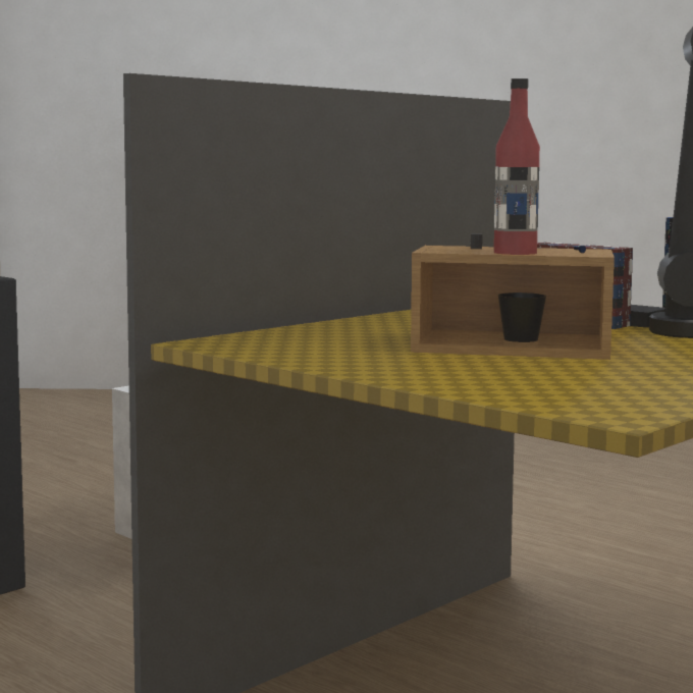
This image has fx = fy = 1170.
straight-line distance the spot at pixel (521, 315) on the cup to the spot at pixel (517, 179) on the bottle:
0.24 m
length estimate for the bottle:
0.3 m
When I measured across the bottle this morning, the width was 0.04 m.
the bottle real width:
0.04 m
